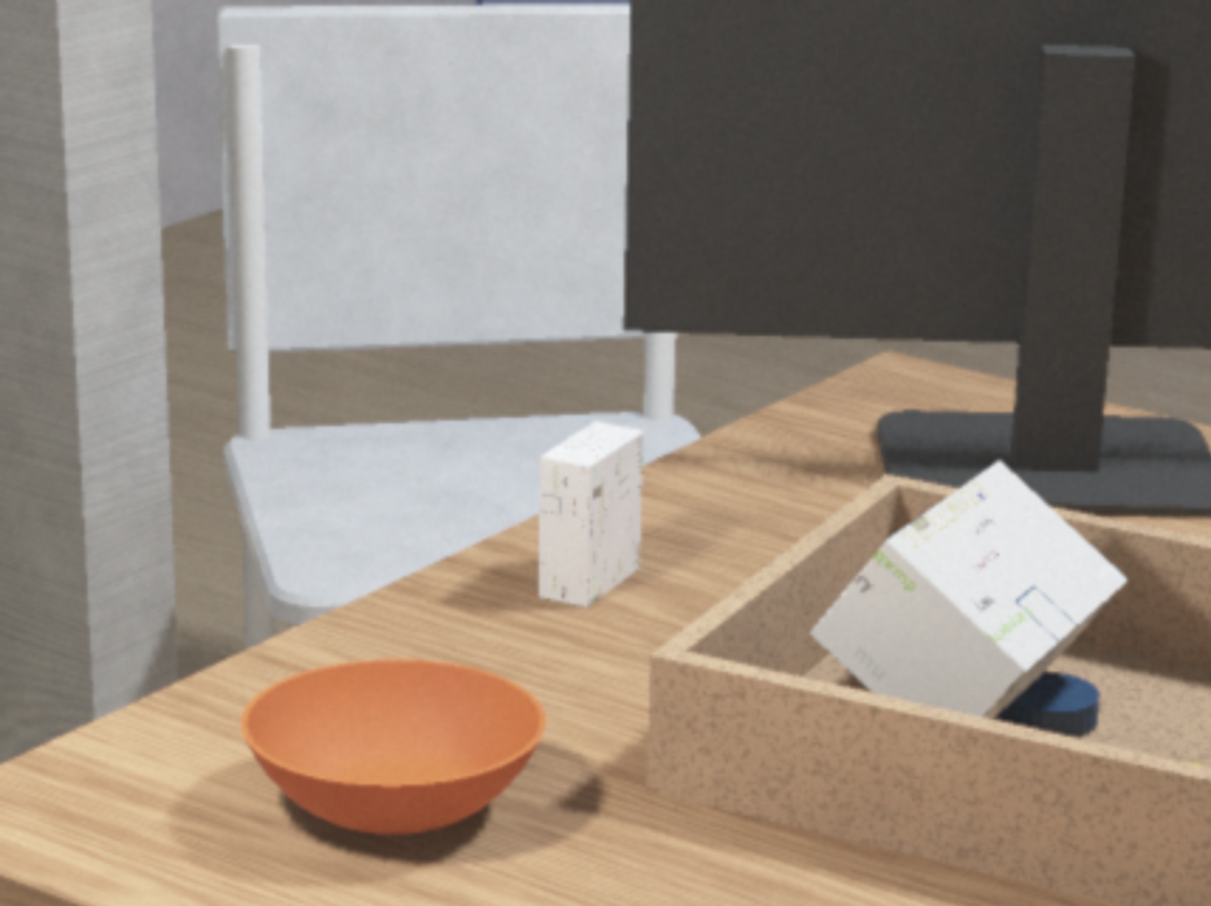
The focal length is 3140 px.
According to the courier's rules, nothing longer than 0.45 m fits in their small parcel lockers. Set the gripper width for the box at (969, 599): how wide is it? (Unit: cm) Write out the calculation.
Distance ~ 155.6 cm
Edge pixels: (893, 537), (1041, 673)
Size in the image = sqrt((1041 - 893)**2 + (673 - 537)**2) = 201 px
Actual size = distance * size in the image / focal length = 155.6 * 201 / 3140 = 10.0 cm
